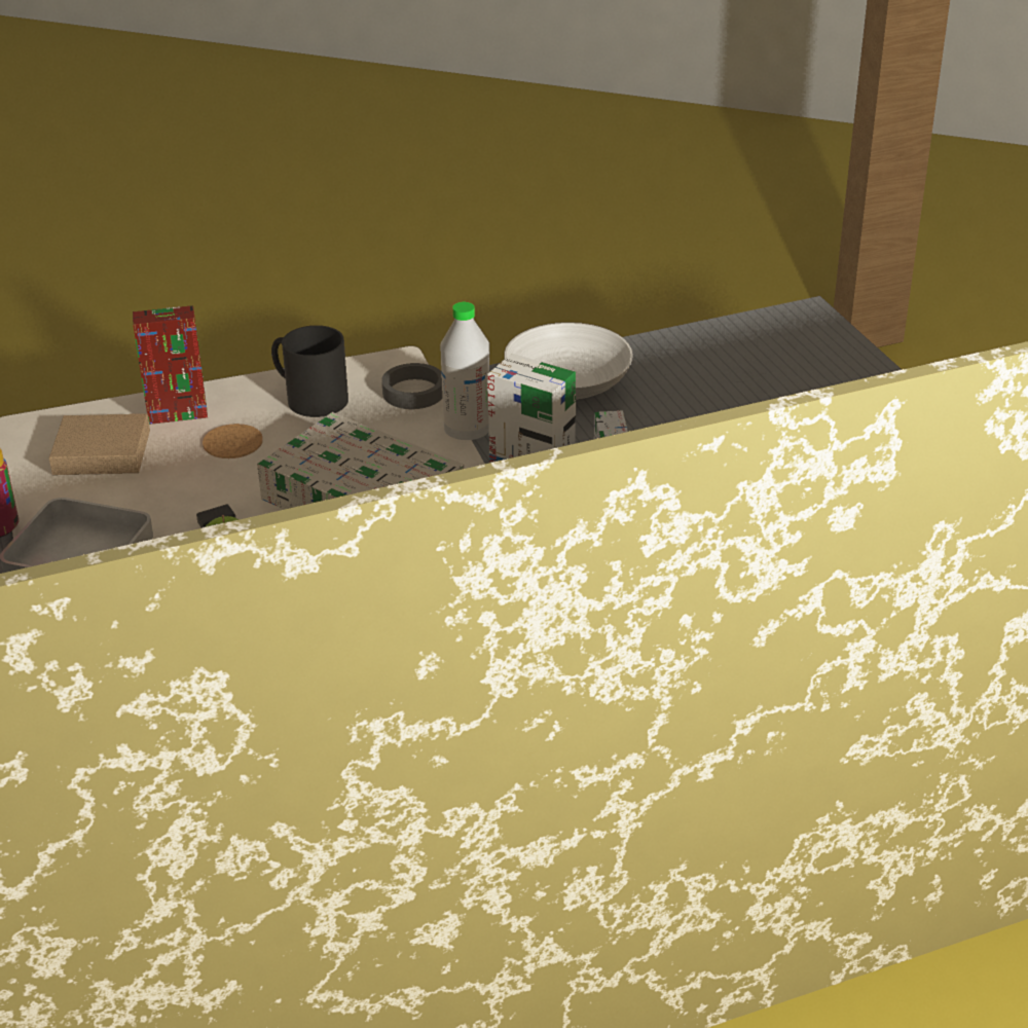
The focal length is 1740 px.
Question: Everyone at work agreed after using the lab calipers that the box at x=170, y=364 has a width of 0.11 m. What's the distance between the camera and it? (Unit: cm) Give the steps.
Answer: Physical size = 11.0 cm (given)
Edge pixels: (140, 368), (200, 360)
Size in pixels = √((200 − 140)² + (368 − 360)²) = 61 px
Distance = focal length × physical size / size in pixels = 1740 × 11.0 / 61 = 313.8 cm
